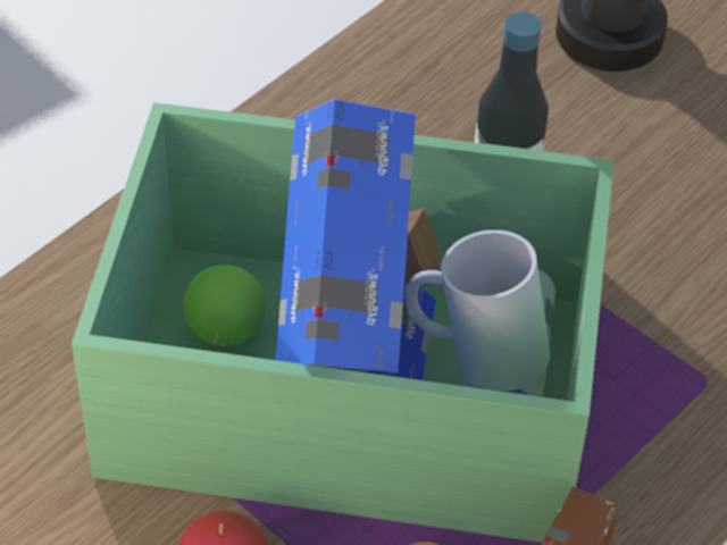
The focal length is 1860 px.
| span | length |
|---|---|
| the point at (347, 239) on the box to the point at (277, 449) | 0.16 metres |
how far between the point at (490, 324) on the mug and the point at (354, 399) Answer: 0.11 metres
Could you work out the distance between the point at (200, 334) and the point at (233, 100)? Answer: 1.17 metres
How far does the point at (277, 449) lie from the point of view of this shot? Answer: 1.27 metres
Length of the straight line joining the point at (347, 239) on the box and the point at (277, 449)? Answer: 0.16 metres
